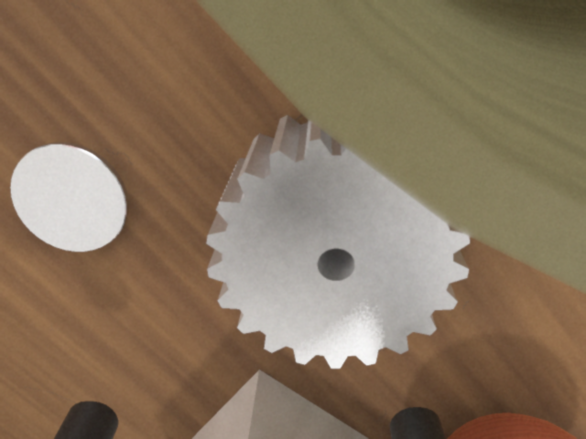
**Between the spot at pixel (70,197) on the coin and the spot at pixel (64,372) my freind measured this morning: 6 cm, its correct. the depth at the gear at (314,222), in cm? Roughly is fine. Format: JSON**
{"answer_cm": 11}

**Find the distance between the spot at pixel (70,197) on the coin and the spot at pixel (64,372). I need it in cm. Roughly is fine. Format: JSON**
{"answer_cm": 6}

